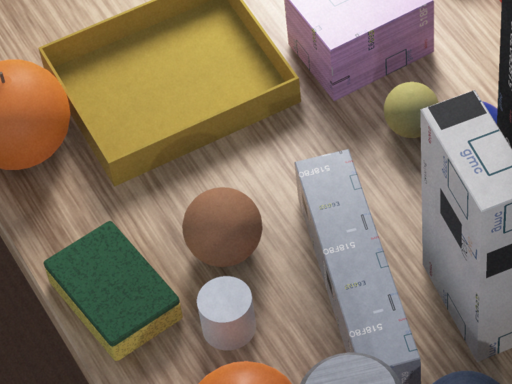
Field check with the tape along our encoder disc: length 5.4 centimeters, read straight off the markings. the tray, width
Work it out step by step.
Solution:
Depth: about 137.8 cm
Edges: (73, 118), (265, 31)
Size in pixels = sqrt((265 - 73)^2 + (118 - 31)^2) = 211 px
Focal length: about 1790 px
Real size = depth * size in pixels / focal length = 137.8 * 211 / 1790 = 16.2 cm
